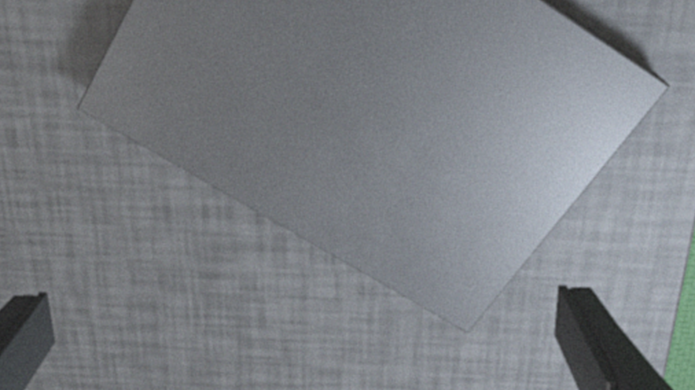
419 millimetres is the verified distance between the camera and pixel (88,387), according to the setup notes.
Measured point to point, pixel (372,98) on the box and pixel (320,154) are 33 millimetres apart.
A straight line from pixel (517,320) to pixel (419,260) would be 69 millimetres long.
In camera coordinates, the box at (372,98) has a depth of 325 millimetres.
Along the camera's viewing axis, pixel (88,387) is 419 millimetres out.
